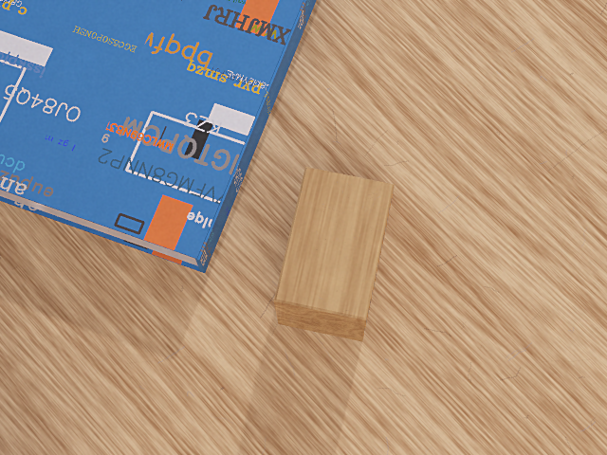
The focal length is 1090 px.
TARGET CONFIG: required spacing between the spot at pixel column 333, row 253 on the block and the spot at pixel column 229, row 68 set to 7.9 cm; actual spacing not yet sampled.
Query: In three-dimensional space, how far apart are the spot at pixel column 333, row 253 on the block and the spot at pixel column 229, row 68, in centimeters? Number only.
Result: 10.9
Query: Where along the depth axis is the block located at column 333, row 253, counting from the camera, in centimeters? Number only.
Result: 45.1
